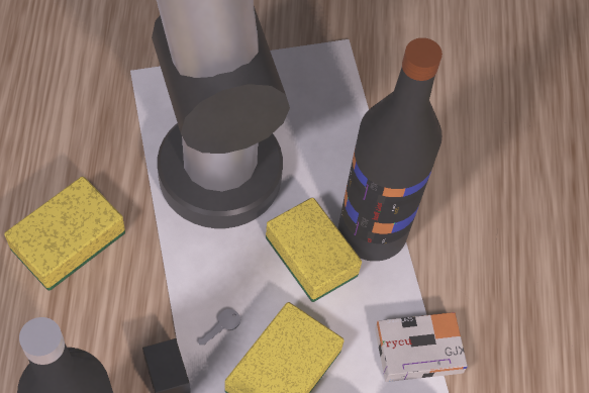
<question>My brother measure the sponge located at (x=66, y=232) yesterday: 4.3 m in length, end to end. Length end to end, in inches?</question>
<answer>That 4.3 m doesn't fit this picture. I'd estimate 4.3 inches.</answer>
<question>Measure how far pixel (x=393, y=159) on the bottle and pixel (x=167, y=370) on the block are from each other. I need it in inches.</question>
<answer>Approx. 11.8 inches</answer>
